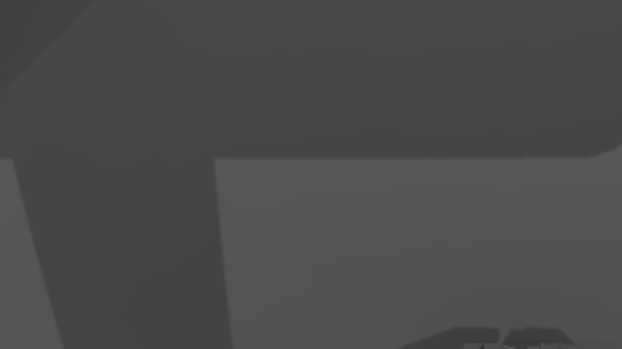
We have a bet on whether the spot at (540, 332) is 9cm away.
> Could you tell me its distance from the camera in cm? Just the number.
10
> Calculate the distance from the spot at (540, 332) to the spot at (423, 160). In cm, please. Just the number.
2.6
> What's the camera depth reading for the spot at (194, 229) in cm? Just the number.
9.3
